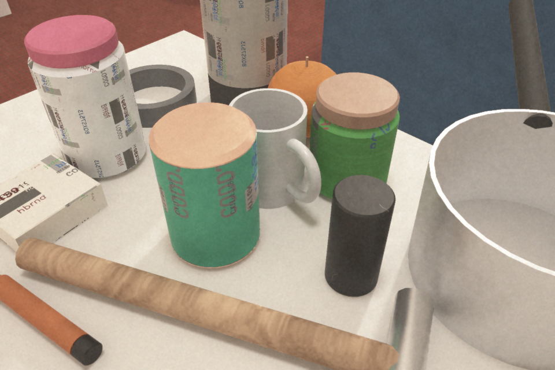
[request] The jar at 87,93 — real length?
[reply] 144 mm.
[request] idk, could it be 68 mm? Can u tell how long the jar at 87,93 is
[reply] 144 mm.
